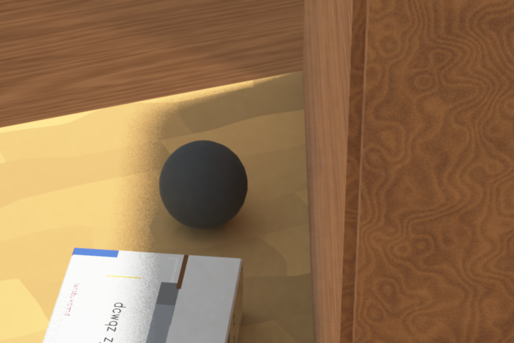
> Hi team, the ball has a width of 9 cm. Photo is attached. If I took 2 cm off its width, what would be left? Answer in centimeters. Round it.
7 cm
